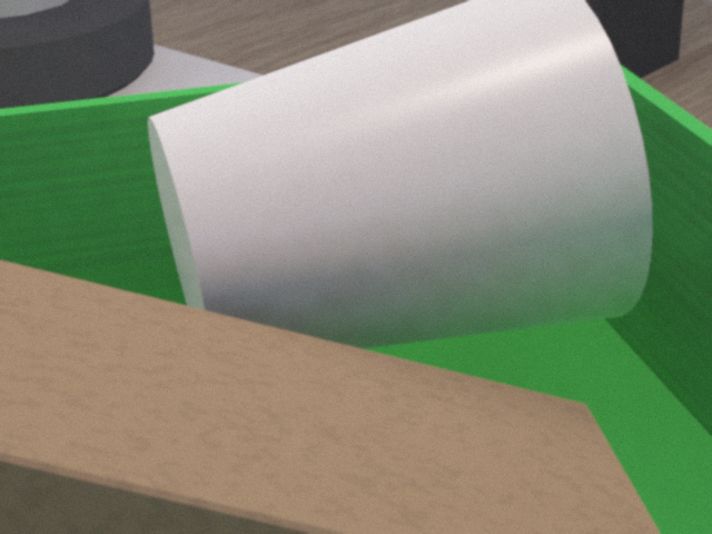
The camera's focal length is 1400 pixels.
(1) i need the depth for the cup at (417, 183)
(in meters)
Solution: roughly 0.29 metres
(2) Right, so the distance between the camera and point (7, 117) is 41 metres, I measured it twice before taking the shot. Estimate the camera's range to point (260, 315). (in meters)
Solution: roughly 0.295 metres
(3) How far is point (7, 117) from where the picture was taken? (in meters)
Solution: I think there's been a mix-up: it looks like 0.355 metres, not 41 metres.
